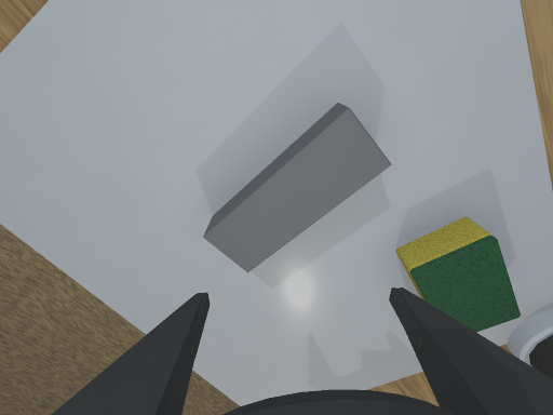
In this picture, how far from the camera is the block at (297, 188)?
179 millimetres
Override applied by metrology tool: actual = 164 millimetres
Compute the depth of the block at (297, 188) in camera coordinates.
164 millimetres
